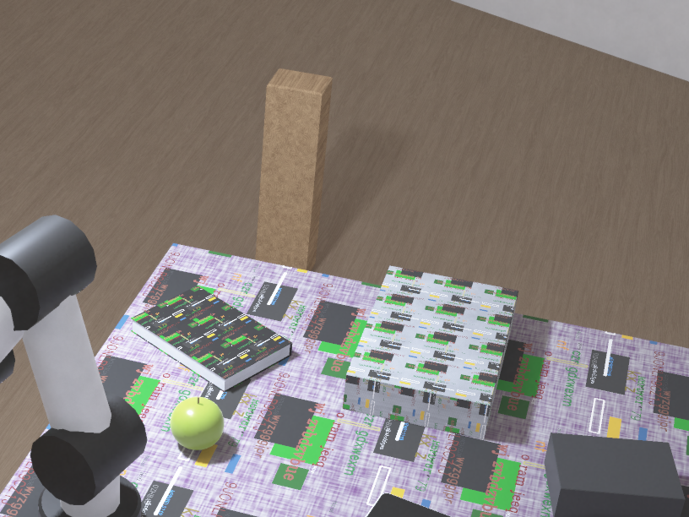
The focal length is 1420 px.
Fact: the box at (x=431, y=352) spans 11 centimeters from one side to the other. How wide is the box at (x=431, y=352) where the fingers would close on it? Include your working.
Physical size ~ 11.0 cm (your figure)
There's nothing to calculate: the width is 11.0 cm.
